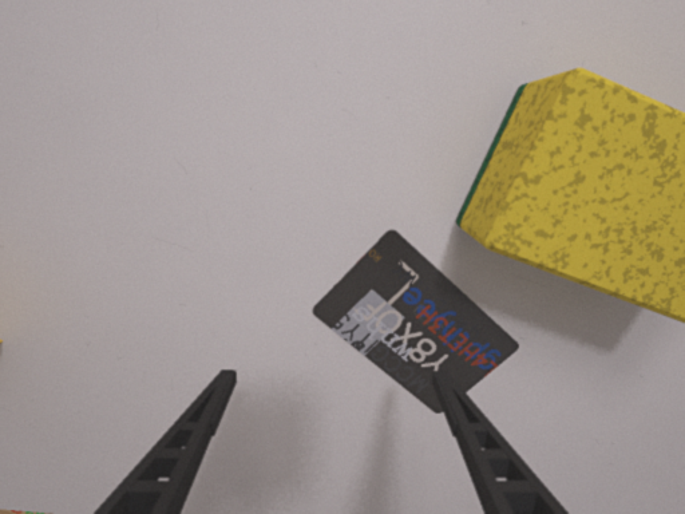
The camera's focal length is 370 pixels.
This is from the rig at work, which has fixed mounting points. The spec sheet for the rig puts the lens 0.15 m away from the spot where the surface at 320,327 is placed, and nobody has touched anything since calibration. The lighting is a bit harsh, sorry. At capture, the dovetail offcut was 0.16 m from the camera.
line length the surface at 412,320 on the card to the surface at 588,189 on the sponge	0.075 m
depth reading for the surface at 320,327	0.15 m
